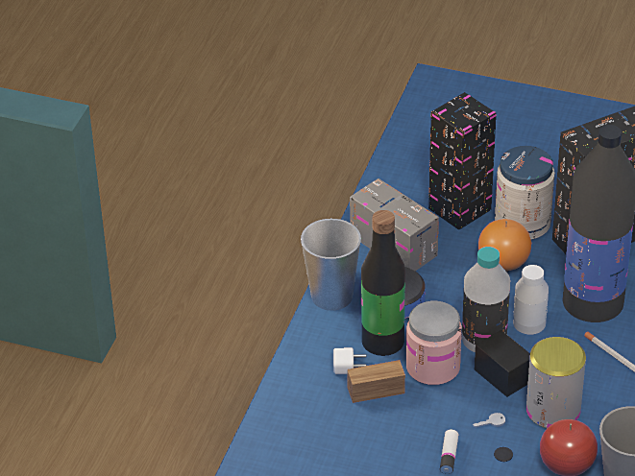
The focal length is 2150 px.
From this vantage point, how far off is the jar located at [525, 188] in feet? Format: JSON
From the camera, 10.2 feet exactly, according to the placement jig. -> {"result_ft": 10.2}
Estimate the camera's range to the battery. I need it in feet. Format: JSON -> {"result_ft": 9.4}
